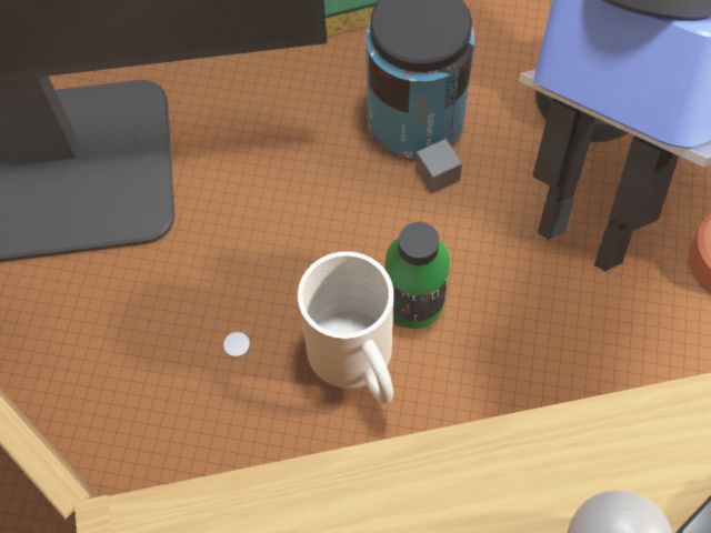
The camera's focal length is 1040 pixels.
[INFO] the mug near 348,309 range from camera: 852 mm
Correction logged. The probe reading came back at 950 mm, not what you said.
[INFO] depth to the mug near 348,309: 950 mm
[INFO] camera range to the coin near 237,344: 943 mm
